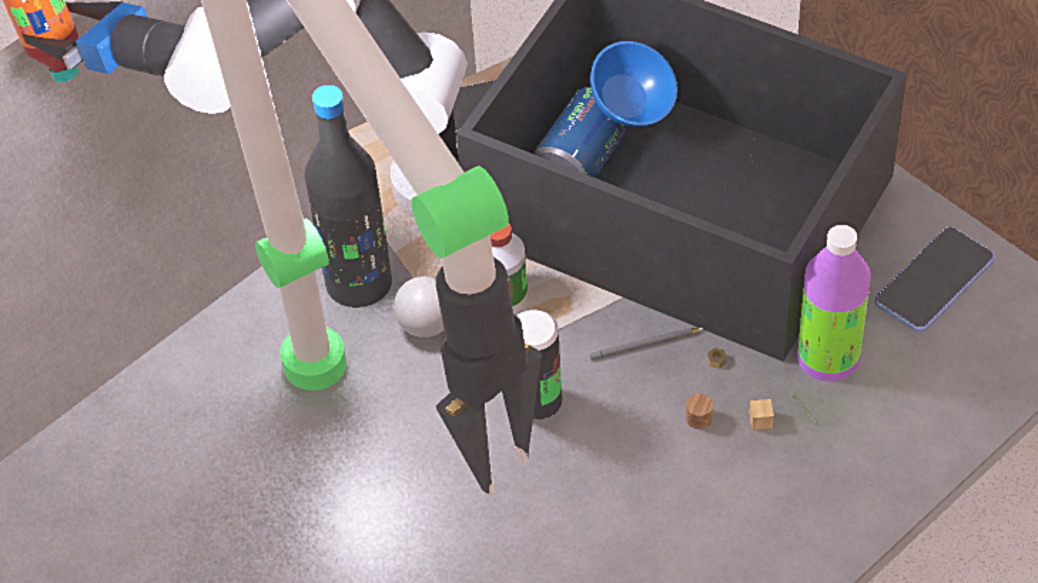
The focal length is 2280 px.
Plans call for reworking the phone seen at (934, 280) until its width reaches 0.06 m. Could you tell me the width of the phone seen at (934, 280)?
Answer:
0.07 m
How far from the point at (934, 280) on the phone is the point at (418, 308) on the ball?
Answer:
0.58 m
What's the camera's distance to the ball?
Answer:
2.48 m
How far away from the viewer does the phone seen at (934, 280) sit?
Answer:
2.56 m
